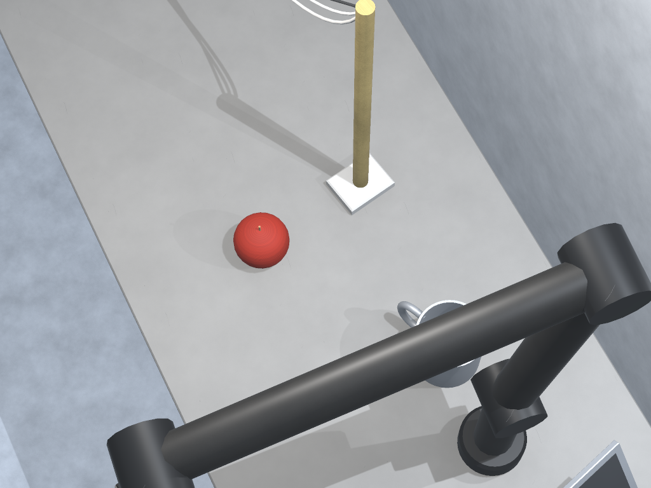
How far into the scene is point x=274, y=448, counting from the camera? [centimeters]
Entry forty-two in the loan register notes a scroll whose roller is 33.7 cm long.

161.9 cm

